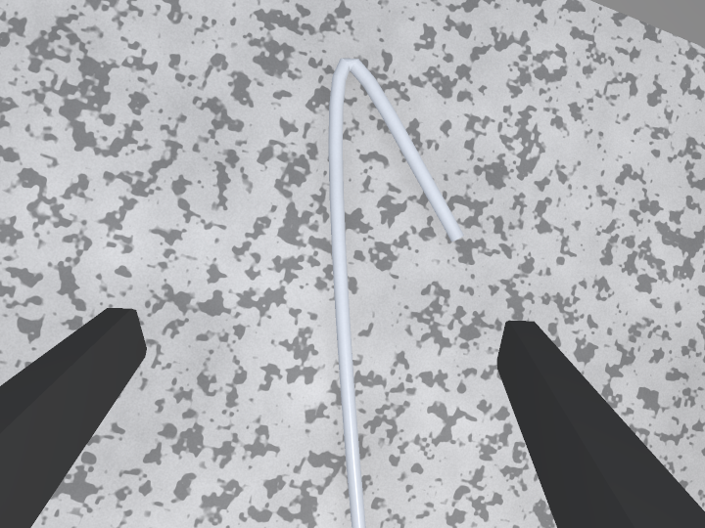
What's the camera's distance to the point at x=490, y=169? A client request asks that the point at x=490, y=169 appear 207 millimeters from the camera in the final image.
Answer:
174 millimeters.
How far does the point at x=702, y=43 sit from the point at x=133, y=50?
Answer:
1389 millimeters.
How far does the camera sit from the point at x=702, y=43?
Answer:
1023 millimeters.
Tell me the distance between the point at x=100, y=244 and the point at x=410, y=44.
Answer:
148 millimeters.
